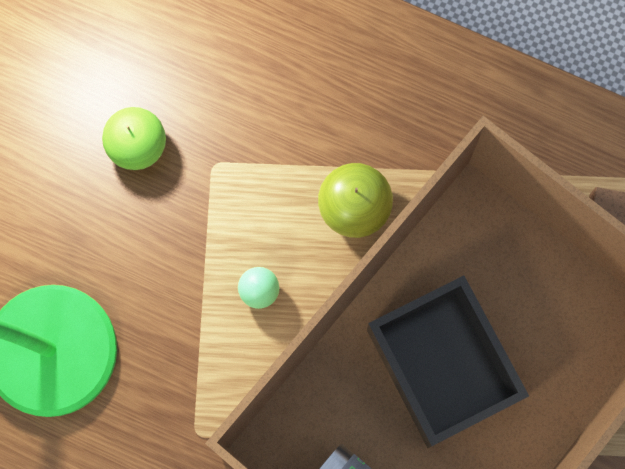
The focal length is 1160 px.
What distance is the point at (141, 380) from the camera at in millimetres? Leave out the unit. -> 1121
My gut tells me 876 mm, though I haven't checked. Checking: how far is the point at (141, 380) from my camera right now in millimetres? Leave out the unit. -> 1121
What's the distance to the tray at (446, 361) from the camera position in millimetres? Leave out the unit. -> 1113
